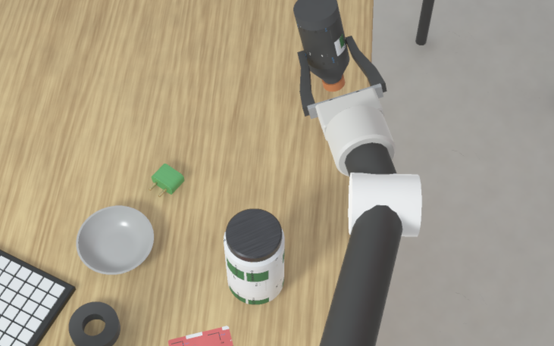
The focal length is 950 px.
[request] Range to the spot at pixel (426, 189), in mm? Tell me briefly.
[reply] 2203 millimeters, roughly.
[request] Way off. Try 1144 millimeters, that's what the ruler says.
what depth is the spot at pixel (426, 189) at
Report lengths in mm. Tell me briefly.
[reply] That's 1144 millimeters.
